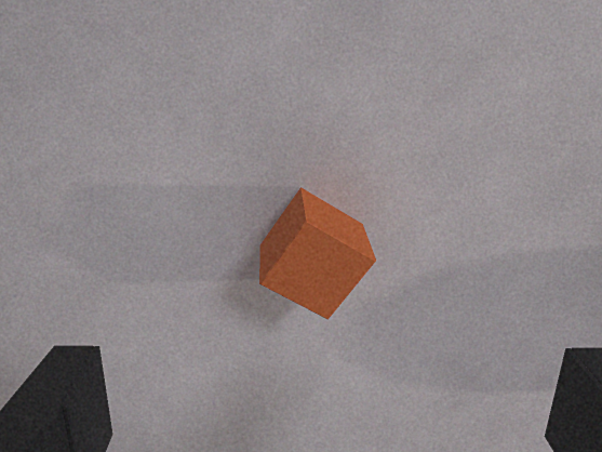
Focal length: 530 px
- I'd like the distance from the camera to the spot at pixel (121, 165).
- Seen from the camera, the spot at pixel (121, 165) lies at a depth of 7 inches.
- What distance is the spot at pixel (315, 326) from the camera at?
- Along the camera's viewing axis, the spot at pixel (315, 326) is 9 inches out.
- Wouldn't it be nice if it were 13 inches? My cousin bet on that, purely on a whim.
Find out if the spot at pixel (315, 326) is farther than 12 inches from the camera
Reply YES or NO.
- NO.
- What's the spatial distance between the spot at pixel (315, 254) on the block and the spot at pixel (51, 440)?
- As the crow flies, the spot at pixel (315, 254) on the block to the spot at pixel (51, 440) is 4 inches.
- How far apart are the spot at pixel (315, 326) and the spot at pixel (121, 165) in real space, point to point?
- The distance from the spot at pixel (315, 326) to the spot at pixel (121, 165) is 4 inches.
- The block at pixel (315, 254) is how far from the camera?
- The depth of the block at pixel (315, 254) is 7 inches.
